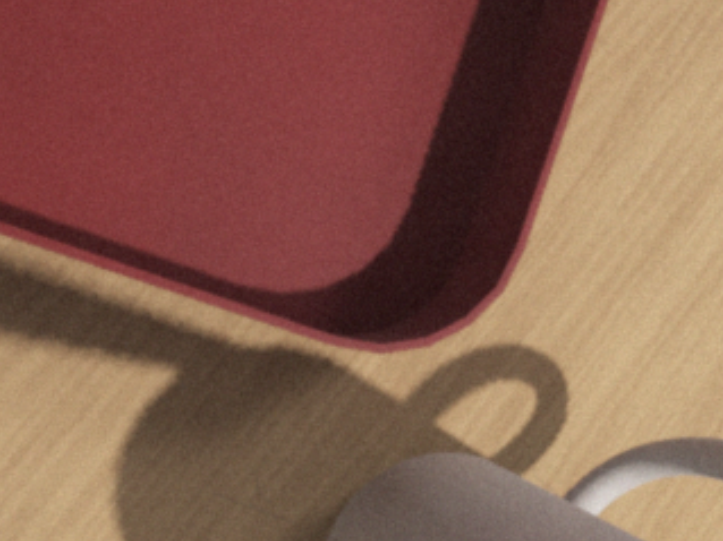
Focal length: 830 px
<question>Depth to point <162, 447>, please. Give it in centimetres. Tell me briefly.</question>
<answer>About 21.3 cm.</answer>
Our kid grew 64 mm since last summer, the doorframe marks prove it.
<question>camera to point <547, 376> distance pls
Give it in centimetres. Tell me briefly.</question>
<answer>Somewhere near 23.8 cm.</answer>
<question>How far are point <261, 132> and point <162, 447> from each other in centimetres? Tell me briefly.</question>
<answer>8.3 cm</answer>
